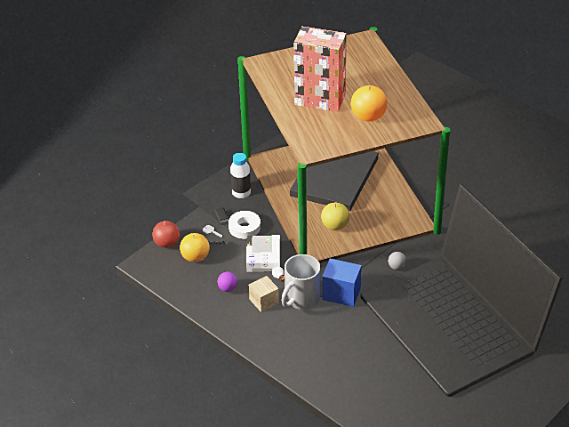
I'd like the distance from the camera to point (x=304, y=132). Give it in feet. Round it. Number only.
8
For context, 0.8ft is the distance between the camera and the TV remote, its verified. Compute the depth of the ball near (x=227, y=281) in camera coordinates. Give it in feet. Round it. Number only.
8
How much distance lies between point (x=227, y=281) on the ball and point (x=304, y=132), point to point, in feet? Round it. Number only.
1
